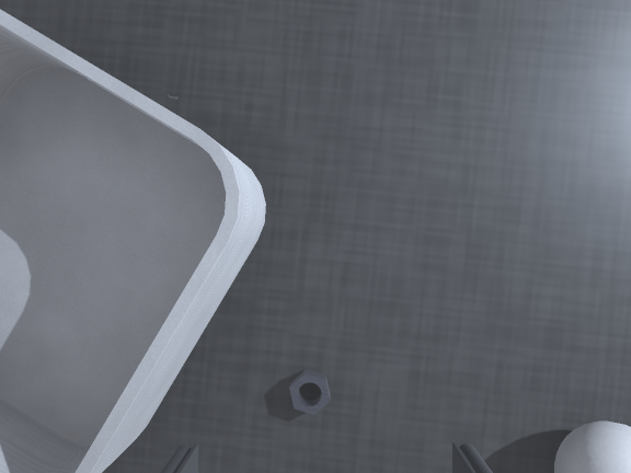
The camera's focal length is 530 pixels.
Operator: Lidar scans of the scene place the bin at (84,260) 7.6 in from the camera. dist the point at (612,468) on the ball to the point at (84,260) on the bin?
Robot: ~7.3 in
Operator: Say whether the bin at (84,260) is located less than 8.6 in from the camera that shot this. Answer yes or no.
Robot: yes
